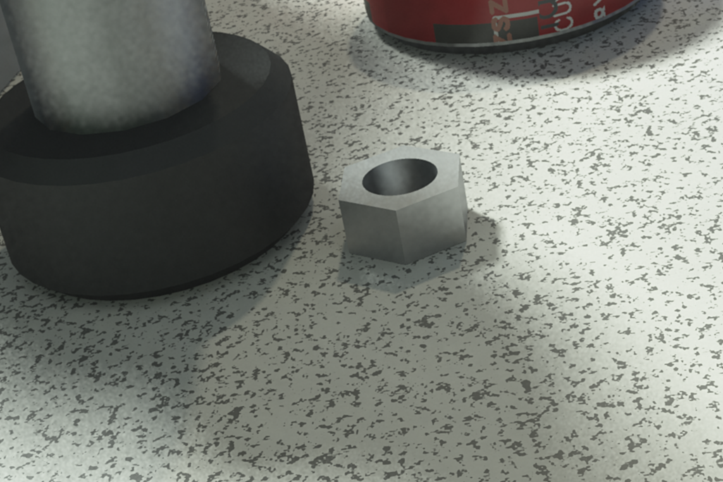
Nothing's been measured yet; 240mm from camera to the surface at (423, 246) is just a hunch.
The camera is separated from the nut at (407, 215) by 307mm.
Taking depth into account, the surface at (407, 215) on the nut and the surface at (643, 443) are 80mm apart.
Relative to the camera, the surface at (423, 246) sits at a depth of 312mm.
